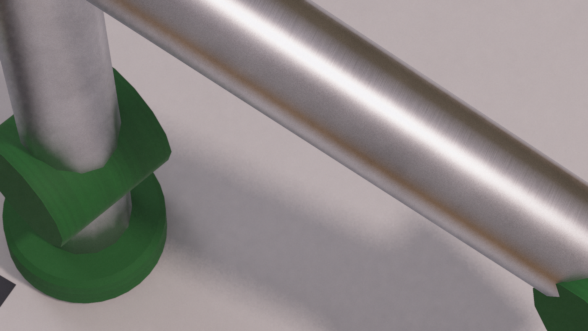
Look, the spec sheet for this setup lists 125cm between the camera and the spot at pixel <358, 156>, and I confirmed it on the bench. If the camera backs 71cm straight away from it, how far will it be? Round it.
196cm
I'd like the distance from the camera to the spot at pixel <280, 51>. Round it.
122cm
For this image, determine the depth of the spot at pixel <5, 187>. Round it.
150cm
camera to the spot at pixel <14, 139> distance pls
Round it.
146cm
